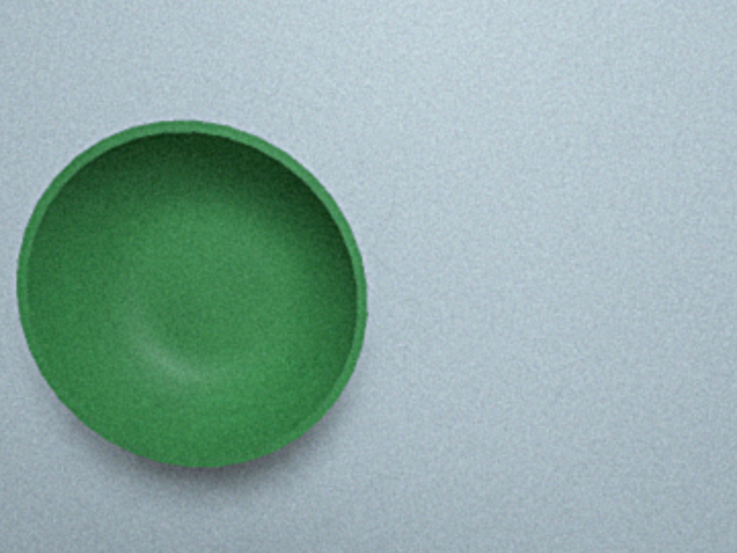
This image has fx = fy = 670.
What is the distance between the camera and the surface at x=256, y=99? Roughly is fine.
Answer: around 0.21 m
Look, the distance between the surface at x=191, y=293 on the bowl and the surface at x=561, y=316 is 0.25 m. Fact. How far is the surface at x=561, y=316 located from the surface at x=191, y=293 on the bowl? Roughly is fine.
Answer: 0.25 m
